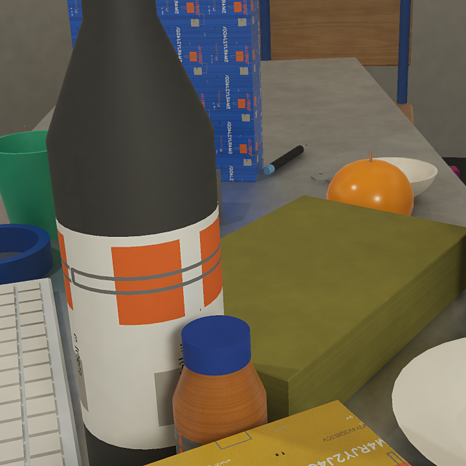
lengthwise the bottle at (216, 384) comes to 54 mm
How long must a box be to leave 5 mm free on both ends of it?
64 mm
